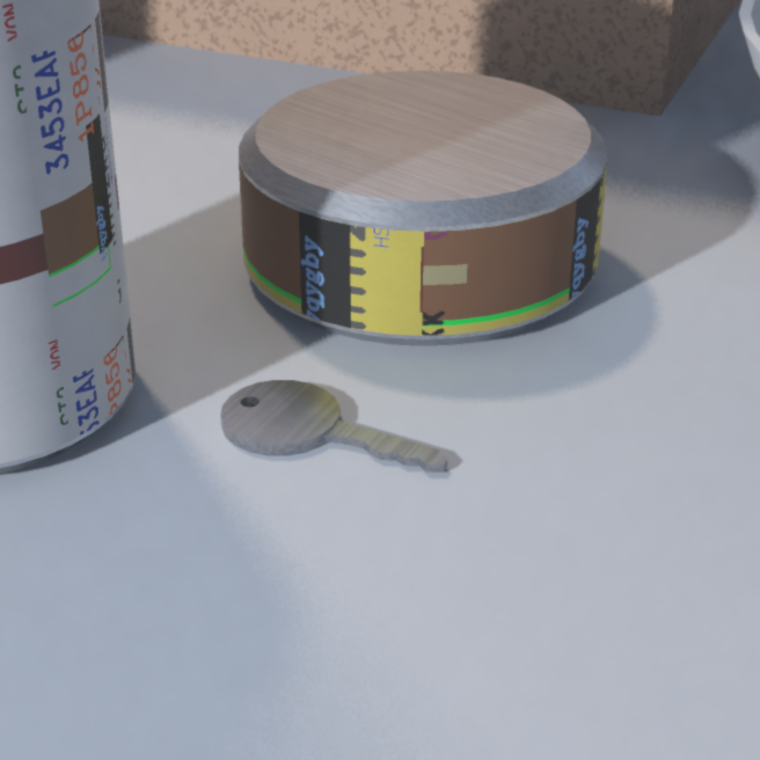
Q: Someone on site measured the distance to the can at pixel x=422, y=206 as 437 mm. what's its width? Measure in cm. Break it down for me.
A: Depth = 43.7 cm (your figure)
Edge pixels: (241, 208), (603, 208)
Size in pixels = 603 - 241 = 362 px
Focal length ≈ 1500 px
Physical size = depth * size in pixels / focal length = 43.7 * 362 / 1500 = 10.5 cm
